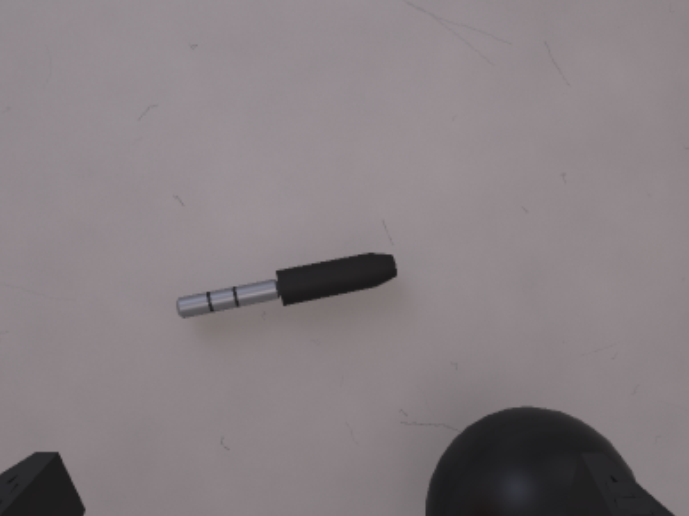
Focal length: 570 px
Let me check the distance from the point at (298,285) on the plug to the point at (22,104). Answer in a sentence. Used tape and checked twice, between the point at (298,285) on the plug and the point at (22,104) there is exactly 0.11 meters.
Between the point at (298,285) on the plug and the point at (22,104), the distance is 0.11 meters.
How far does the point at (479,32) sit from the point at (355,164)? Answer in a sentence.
In the real scene, the point at (355,164) and the point at (479,32) are separated by 0.073 meters, point to point.
